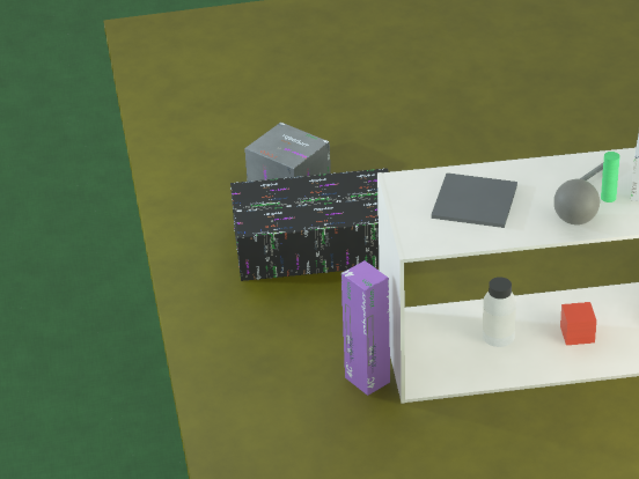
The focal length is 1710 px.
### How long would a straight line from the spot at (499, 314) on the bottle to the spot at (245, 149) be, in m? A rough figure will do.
0.5 m

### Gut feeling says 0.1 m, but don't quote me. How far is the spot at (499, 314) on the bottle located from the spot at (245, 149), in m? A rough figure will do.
0.5 m

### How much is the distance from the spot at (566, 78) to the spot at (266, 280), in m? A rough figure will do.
0.7 m

